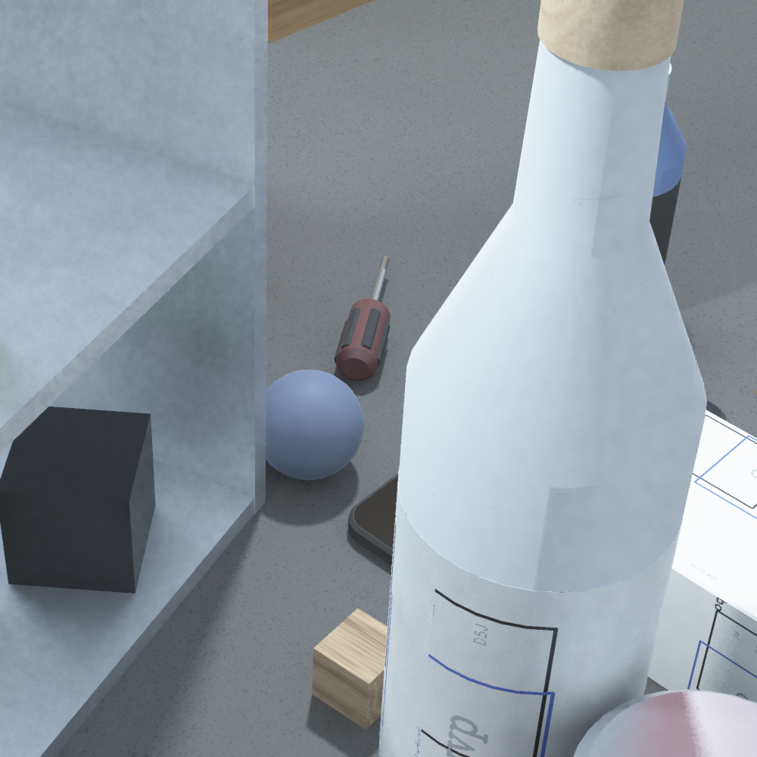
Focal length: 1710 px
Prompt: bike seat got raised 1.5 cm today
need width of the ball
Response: 4 cm

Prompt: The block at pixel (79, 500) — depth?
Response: 58 cm

